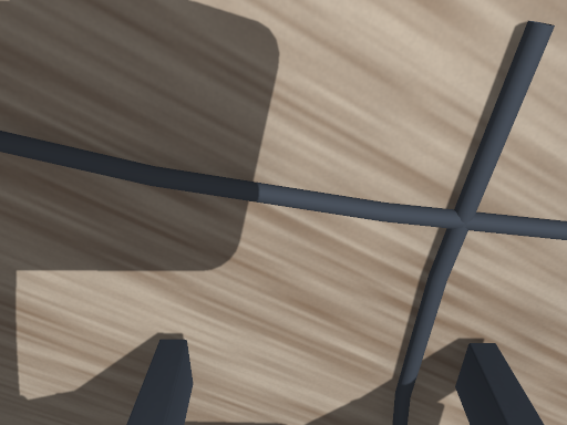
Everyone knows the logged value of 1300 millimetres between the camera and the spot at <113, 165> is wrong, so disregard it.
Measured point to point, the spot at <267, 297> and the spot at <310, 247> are 16 millimetres apart.
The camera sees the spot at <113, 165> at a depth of 75 millimetres.
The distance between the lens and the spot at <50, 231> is 87 millimetres.
